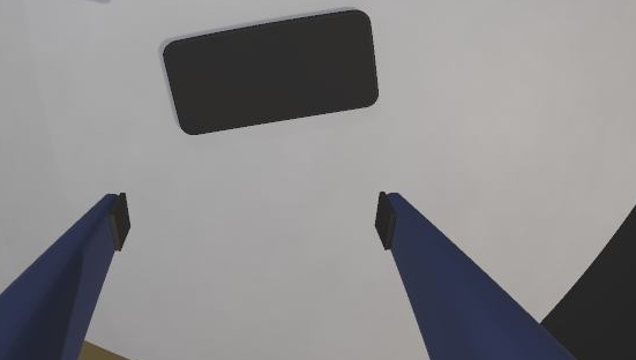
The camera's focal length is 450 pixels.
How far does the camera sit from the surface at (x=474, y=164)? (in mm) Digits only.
380
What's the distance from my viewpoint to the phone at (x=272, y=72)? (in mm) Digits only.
318
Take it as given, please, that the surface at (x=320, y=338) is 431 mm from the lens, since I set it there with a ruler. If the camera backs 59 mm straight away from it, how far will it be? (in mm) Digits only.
490
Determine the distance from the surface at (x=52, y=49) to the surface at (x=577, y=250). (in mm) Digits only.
517
